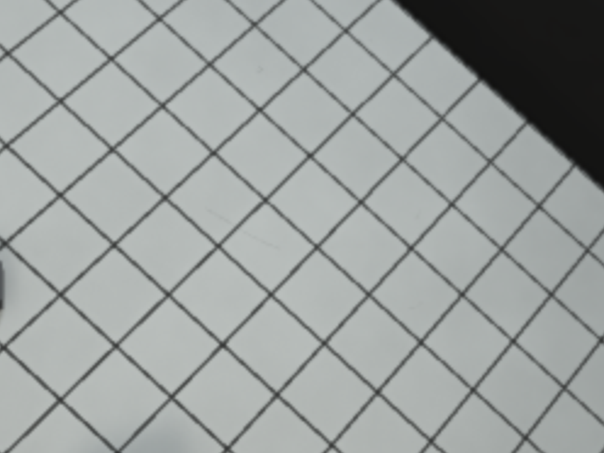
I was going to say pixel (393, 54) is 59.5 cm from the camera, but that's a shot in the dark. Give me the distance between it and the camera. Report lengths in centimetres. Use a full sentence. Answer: Measured from the camera, pixel (393, 54) is 53.4 cm away.
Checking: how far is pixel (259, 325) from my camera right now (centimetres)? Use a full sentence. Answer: Seen from the camera, pixel (259, 325) lies at a depth of 47.4 cm.
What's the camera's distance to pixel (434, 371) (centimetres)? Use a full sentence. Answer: In camera coordinates, pixel (434, 371) has a depth of 48.3 cm.
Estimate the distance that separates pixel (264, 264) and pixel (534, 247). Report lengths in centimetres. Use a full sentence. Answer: Going straight from pixel (264, 264) to pixel (534, 247) covers 12.5 cm.
